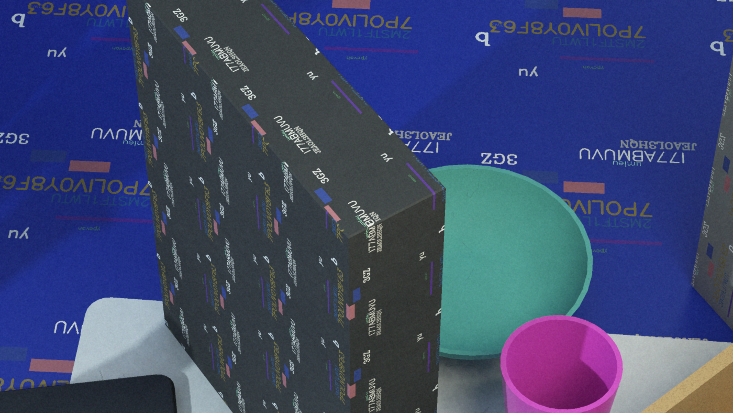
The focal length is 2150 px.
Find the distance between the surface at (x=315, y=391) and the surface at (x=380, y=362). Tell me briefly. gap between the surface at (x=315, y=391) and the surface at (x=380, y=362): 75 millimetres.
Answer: Straight line: 75 millimetres.
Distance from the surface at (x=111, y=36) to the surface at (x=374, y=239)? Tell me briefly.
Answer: 654 millimetres
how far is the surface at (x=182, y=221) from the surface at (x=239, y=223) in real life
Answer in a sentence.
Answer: It comes to 111 millimetres.
